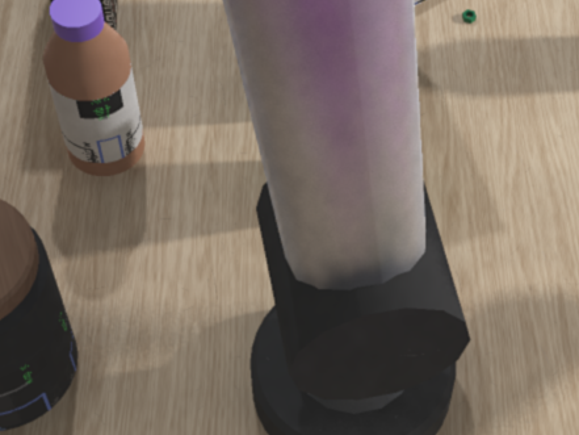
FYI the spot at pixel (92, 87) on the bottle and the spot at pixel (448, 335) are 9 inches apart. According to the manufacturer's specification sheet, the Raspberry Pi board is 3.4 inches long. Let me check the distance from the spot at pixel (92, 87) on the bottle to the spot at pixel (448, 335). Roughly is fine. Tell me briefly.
Straight line: 9 inches.
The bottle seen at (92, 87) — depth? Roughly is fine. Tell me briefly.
23 inches from the camera.
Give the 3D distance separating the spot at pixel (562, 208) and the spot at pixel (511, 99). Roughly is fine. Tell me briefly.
Straight line: 3 inches.
